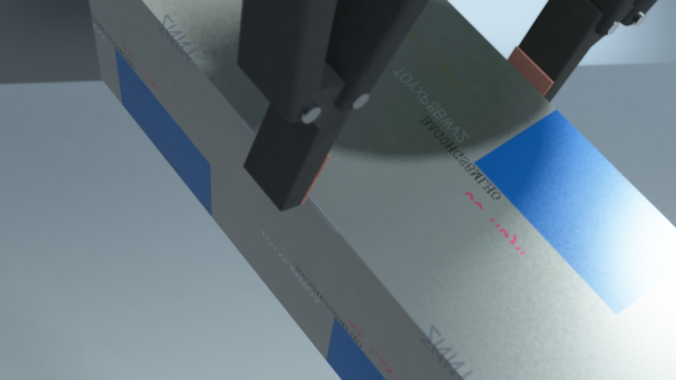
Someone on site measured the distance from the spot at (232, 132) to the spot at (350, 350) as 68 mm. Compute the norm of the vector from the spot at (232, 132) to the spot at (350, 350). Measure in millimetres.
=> 68 mm
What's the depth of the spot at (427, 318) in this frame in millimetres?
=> 266 mm
